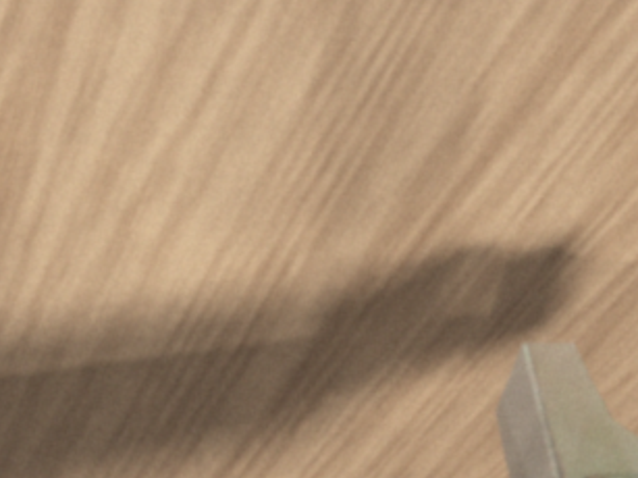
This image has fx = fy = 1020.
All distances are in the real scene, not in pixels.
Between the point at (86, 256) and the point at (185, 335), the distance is 2.3 centimetres.
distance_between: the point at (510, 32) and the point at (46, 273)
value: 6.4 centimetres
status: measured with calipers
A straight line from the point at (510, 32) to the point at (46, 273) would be 6.4 centimetres long.
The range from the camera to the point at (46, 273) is 12.9 centimetres.
